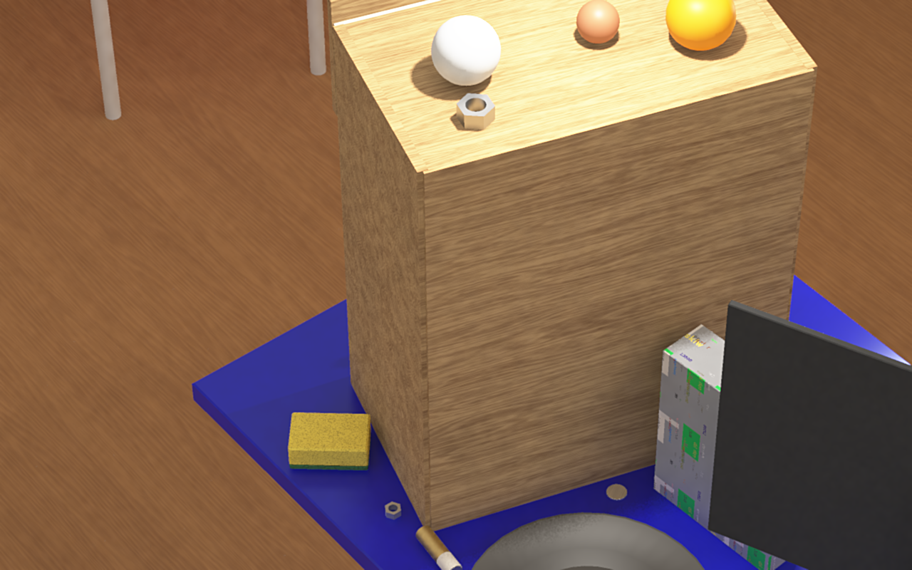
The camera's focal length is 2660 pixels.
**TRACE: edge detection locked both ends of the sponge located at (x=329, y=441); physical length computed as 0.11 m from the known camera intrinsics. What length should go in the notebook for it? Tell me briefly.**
0.11 m end to end.

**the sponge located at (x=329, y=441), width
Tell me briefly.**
0.08 m

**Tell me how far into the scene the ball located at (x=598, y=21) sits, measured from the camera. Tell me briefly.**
3.25 m from the camera.

